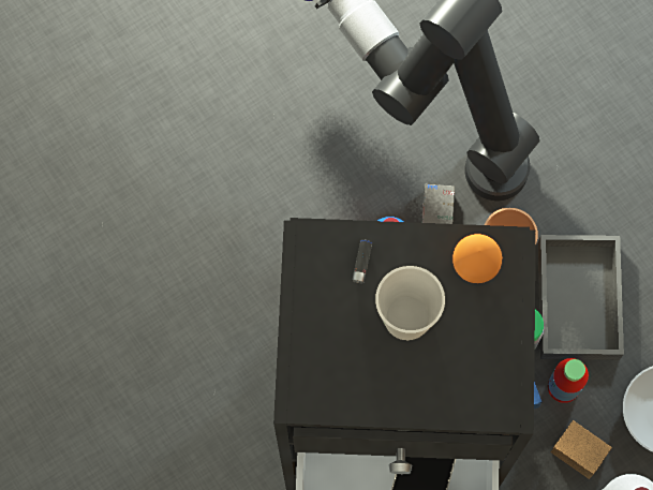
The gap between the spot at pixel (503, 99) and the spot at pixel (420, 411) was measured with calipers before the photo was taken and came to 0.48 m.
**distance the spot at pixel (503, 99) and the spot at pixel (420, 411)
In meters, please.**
0.48 m

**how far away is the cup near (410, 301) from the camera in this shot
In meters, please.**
1.42 m

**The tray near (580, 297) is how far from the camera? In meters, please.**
1.91 m

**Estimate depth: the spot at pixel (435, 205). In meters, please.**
1.91 m

